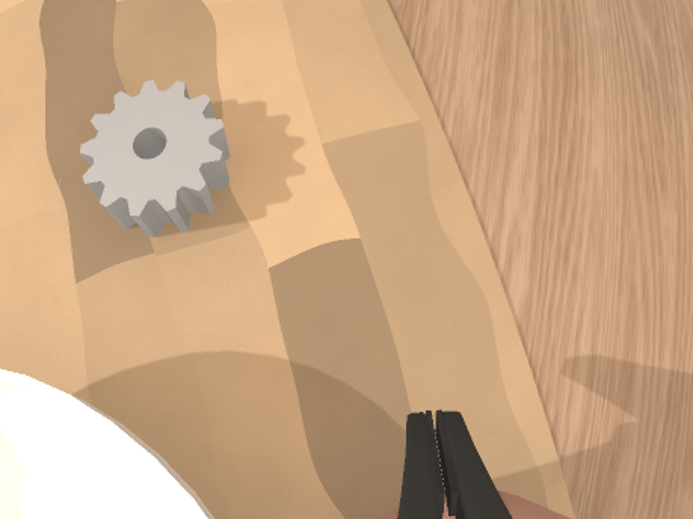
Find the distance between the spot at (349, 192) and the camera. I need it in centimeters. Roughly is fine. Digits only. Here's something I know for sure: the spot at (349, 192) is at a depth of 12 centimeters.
12
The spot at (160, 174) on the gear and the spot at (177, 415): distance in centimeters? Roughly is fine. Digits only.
5
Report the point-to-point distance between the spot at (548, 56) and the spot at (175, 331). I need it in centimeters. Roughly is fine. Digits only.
13
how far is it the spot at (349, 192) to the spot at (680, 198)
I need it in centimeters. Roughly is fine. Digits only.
11
